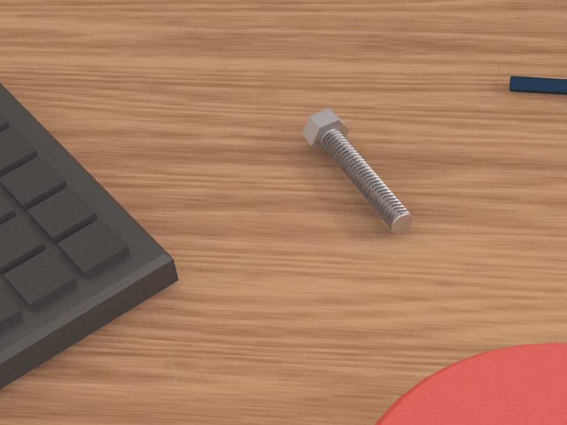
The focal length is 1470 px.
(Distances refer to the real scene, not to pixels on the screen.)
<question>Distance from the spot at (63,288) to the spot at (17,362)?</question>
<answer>26 millimetres</answer>
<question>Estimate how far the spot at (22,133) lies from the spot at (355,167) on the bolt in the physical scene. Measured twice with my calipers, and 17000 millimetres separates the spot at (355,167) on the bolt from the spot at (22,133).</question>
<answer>It looks closer to 114 millimetres, so I'd double-check that 17000 millimetres.</answer>
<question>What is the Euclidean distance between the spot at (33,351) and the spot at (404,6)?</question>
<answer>198 millimetres</answer>
